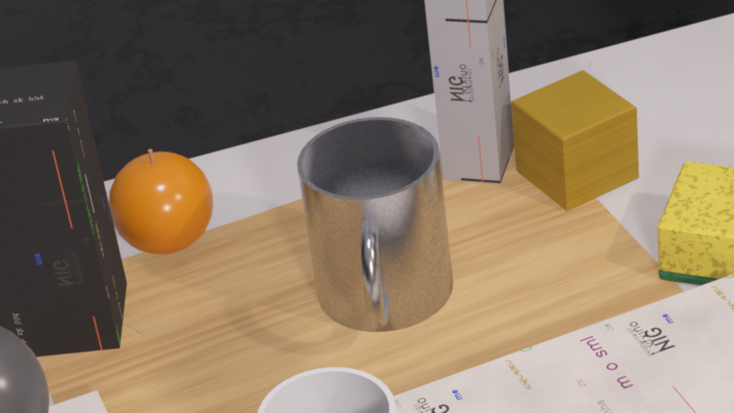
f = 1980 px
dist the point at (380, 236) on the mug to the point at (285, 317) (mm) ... 96
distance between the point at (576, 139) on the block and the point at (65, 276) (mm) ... 317
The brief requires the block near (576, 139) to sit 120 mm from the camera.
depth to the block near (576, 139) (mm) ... 1203
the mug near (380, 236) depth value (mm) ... 1115
